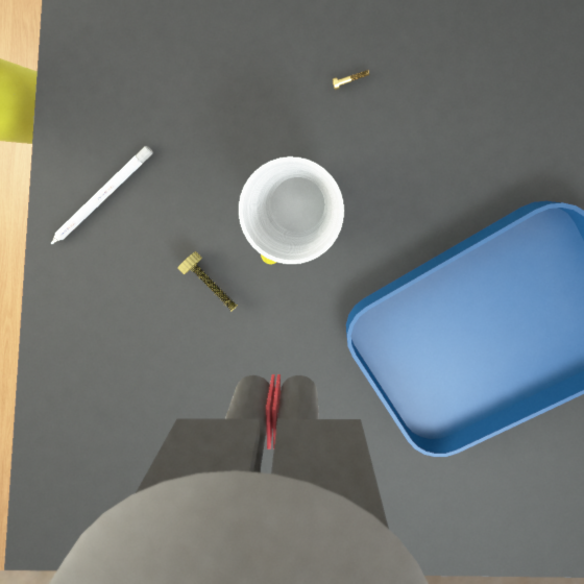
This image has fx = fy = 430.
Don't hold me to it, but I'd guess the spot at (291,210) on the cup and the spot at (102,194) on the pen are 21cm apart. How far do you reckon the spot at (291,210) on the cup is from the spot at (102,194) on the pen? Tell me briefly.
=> roughly 18.2cm
